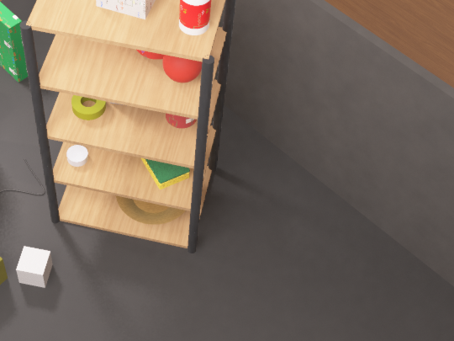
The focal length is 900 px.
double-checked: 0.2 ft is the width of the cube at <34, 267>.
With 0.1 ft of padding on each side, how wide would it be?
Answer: 0.4 ft.
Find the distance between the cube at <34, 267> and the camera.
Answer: 5.6 ft.
